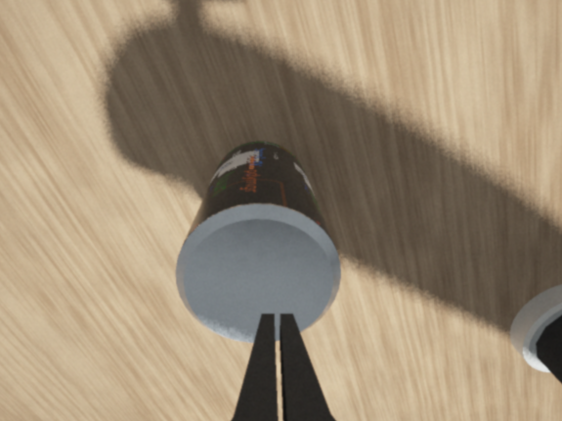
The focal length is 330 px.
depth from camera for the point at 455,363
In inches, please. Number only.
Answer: 12.7
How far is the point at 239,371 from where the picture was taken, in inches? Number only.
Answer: 12.3
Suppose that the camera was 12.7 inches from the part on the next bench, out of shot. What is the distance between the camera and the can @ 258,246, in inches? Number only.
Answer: 4.8
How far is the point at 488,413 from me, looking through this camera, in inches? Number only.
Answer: 14
